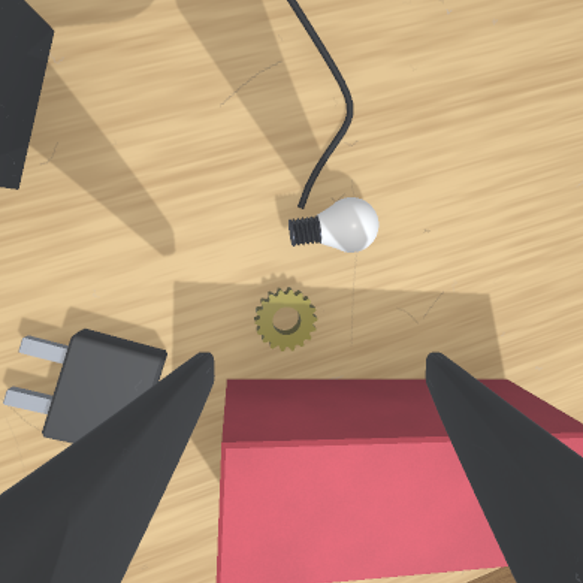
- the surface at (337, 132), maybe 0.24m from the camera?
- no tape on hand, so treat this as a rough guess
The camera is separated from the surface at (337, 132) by 0.19m.
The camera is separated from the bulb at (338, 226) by 0.18m.
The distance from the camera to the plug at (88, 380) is 0.18m.
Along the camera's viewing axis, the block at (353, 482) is 0.15m out.
